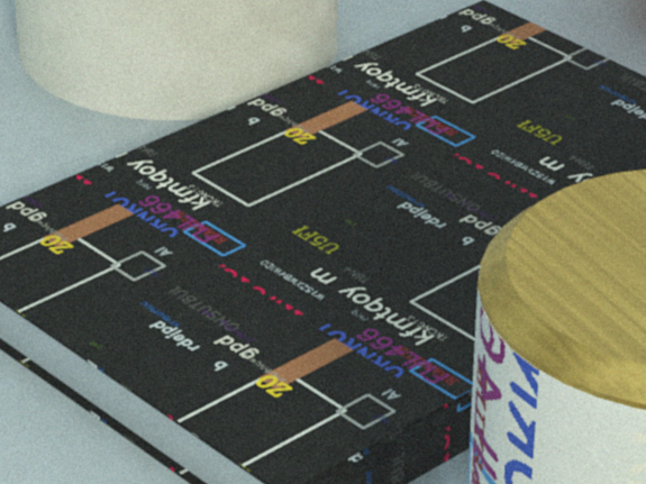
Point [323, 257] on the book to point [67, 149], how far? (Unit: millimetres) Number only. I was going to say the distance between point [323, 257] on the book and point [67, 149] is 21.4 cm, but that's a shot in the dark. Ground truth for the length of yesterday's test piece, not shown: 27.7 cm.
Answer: 102
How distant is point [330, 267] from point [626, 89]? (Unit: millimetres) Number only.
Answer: 117
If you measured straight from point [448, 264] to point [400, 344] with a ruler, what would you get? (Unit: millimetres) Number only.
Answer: 35
